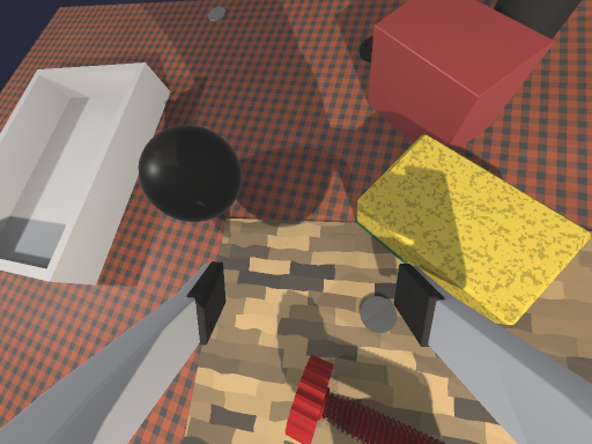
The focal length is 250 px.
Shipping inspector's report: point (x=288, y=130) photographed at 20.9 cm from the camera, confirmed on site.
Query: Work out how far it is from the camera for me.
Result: 20.9 cm
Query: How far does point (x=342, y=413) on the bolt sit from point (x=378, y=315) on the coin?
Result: 5.4 cm
